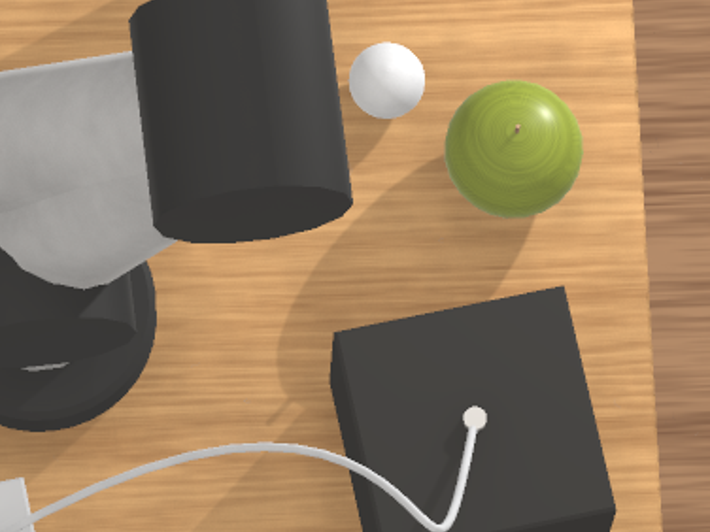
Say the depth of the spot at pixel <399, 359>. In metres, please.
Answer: The camera is 3.17 metres from the spot at pixel <399, 359>.
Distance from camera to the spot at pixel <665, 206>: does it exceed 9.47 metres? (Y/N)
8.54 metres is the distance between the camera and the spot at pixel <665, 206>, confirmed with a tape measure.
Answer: N
